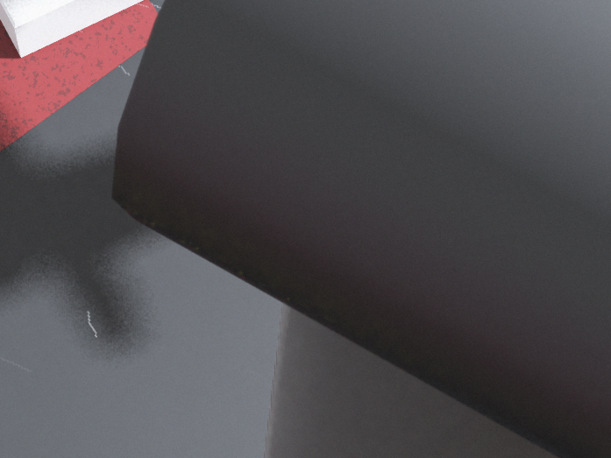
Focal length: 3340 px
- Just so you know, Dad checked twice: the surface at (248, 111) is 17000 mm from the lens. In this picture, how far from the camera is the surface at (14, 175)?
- Looks like 1029 mm.
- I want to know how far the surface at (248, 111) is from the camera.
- About 473 mm, going by the photo. Is 17000 mm a typo?
